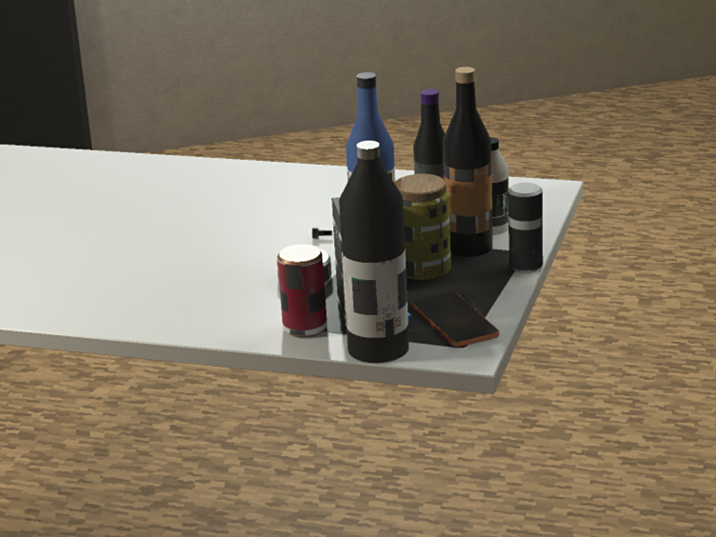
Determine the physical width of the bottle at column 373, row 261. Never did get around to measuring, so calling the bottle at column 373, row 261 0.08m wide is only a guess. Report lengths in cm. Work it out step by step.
Distance ≈ 223.1 cm
Opposite edges: (342, 253), (405, 250)
Size in pixels = √((405 − 342)² + (253 − 250)²) = 63 px
Focal length ≈ 1620 px
Actual size = distance × size in pixels ÷ focal length = 223.1 × 63 ÷ 1620 = 8.7 cm
